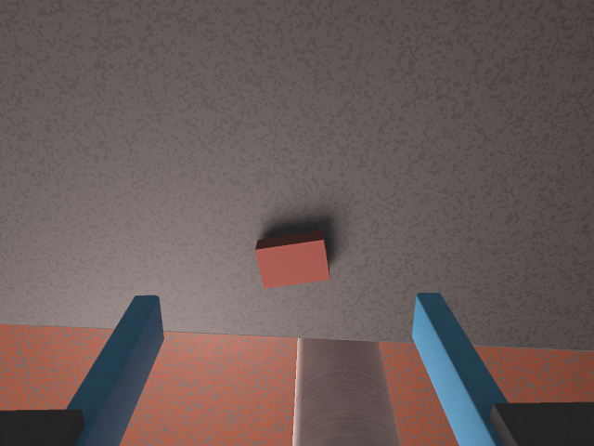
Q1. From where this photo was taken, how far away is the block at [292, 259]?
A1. 180 mm

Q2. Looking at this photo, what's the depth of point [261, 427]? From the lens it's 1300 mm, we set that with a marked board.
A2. 1300 mm

